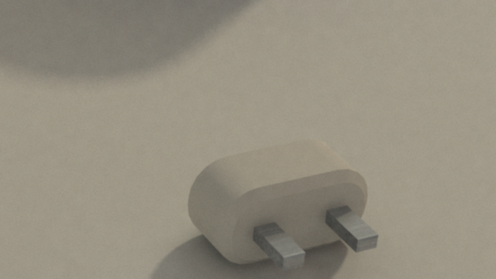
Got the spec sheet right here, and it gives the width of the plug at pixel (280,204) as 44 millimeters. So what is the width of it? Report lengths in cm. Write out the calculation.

Actual span = 4.4 cm, as given
There's nothing to calculate: the width is 4.4 cm.
